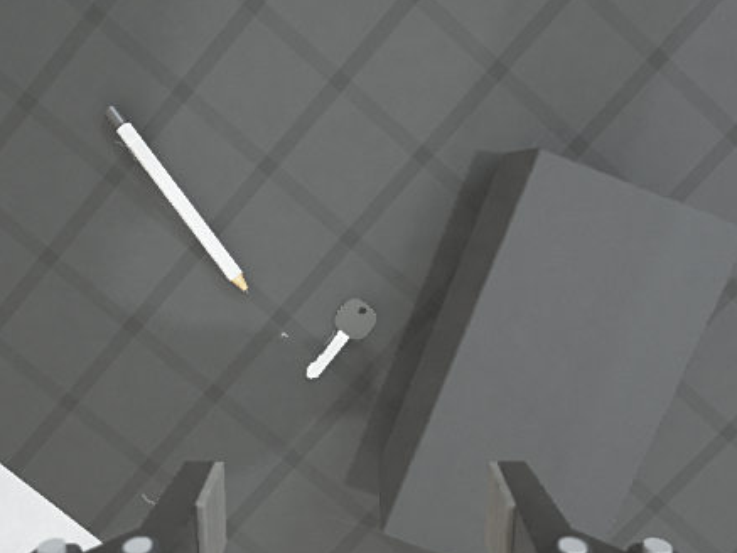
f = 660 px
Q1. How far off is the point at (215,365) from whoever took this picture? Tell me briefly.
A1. Relative to the camera, the point at (215,365) sits at a depth of 336 millimetres.

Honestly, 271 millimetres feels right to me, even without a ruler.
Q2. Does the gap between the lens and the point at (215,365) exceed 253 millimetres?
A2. Yes

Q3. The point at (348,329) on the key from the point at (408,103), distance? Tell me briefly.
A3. The point at (348,329) on the key and the point at (408,103) are 115 millimetres apart.

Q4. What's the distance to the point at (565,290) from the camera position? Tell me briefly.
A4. The distance between the lens and the point at (565,290) is 261 millimetres.

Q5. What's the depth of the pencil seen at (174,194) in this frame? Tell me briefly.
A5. Measured from the camera, the pencil seen at (174,194) is 315 millimetres away.

